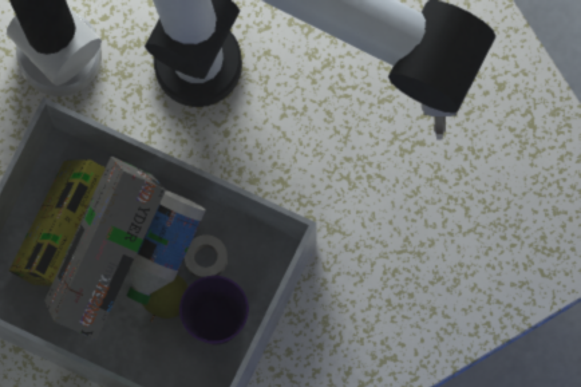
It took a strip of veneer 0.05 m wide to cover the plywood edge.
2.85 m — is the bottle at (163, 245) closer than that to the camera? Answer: No.
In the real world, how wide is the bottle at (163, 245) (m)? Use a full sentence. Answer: The span of the bottle at (163, 245) from edge to edge is 0.06 m.
